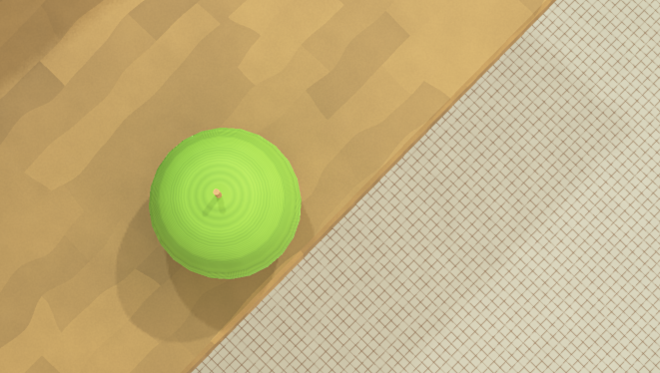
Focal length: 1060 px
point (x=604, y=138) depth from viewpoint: 55.9 inches
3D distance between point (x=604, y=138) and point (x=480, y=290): 10.4 inches
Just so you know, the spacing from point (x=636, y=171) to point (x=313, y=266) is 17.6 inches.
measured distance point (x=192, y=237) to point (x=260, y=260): 1.2 inches
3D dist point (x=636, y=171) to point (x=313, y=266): 17.6 inches
